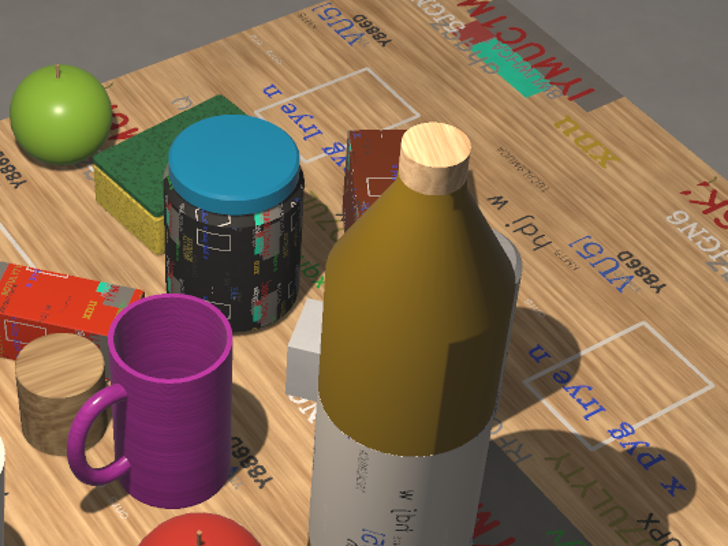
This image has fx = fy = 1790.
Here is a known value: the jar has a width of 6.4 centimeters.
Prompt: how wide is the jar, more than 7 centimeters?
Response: no

